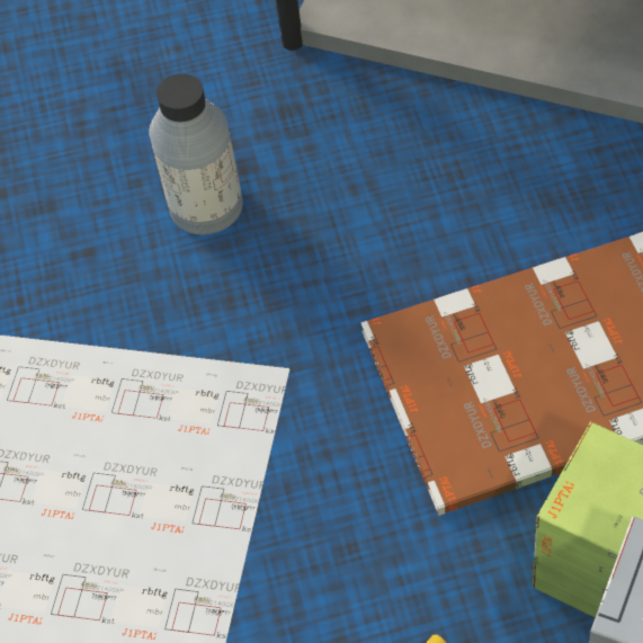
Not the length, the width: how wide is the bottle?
It's about 5 cm across.
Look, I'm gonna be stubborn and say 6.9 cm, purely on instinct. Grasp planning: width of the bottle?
Somewhere near 5 cm.
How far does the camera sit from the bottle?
It's about 105.7 cm away.
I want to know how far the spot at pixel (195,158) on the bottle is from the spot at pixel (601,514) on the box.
roughly 36.7 cm
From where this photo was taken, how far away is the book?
Around 104.7 cm.
